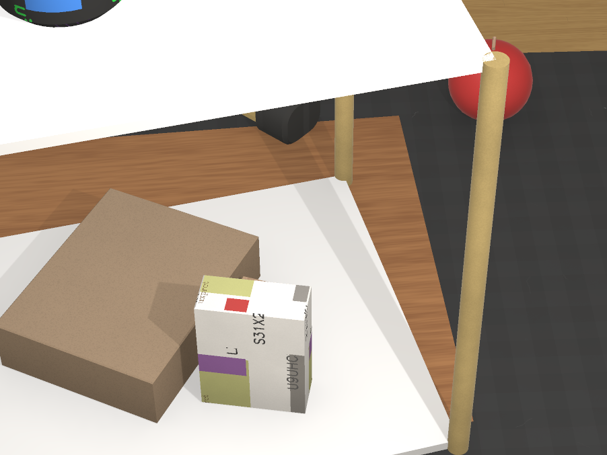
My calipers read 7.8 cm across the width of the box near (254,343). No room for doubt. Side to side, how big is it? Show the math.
Real span = 7.8 cm (from the question)
So the width is 7.8 cm.
